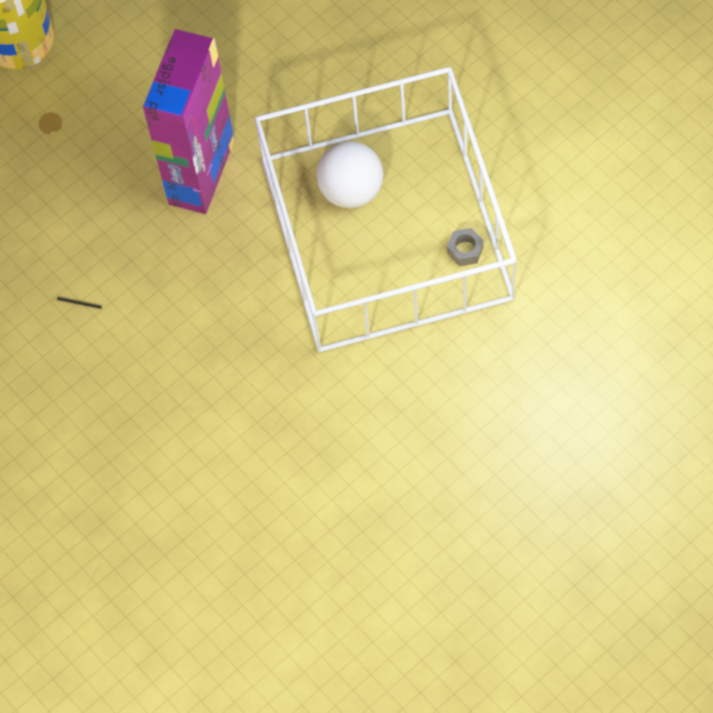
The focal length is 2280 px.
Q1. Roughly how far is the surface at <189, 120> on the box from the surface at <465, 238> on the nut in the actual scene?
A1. About 31 cm

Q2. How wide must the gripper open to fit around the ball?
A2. About 7 cm

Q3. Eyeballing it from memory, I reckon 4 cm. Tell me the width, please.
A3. About 7 cm

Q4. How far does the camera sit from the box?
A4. About 215 cm

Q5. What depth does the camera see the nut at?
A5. About 227 cm

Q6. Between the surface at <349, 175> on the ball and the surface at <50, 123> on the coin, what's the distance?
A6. About 33 cm

